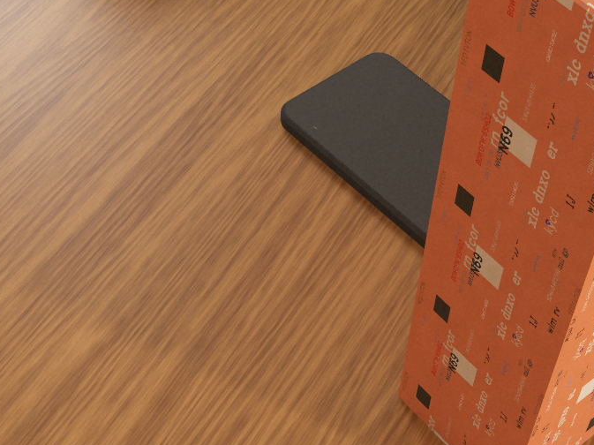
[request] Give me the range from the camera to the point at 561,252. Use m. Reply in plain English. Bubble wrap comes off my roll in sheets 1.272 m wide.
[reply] Along the camera's viewing axis, the point at 561,252 is 0.341 m out.
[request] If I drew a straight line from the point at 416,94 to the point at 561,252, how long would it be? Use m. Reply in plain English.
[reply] The Euclidean distance from the point at 416,94 to the point at 561,252 measures 0.24 m.
